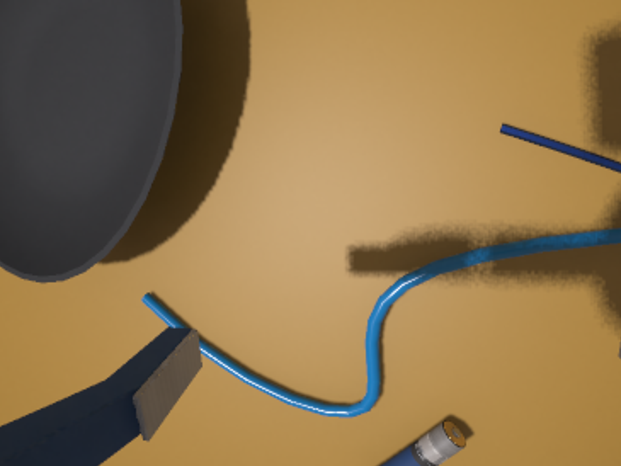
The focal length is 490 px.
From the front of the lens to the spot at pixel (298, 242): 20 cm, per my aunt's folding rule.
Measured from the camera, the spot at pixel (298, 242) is 20 cm away.
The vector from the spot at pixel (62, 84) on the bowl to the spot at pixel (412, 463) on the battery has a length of 25 cm.
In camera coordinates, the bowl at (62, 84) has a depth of 23 cm.
